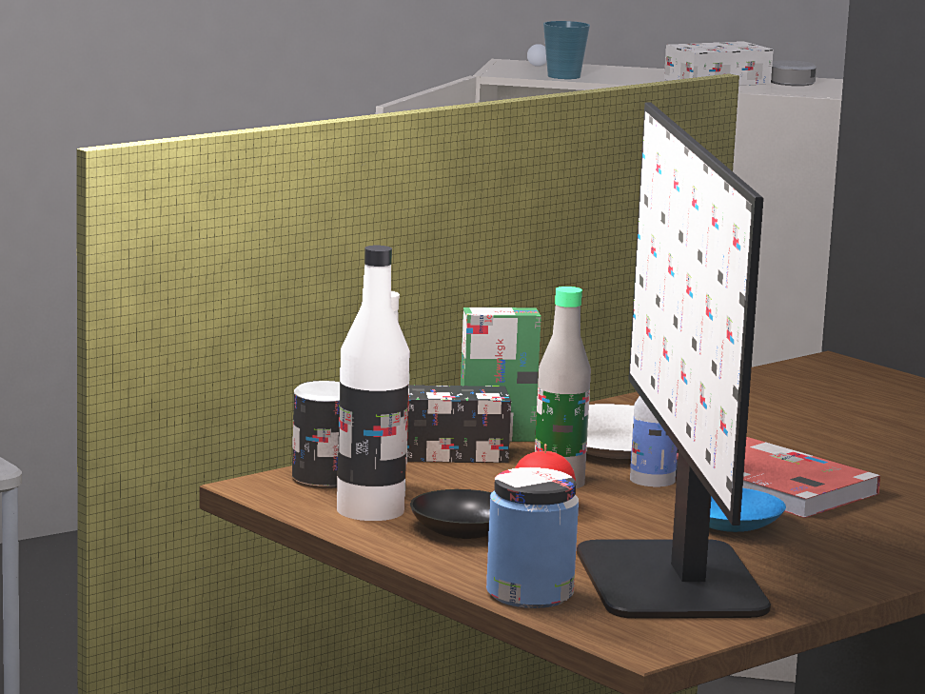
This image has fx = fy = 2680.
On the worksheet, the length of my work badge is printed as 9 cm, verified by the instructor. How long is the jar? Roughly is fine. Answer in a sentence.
The true length of the jar, not its pixel size, is 14 cm.
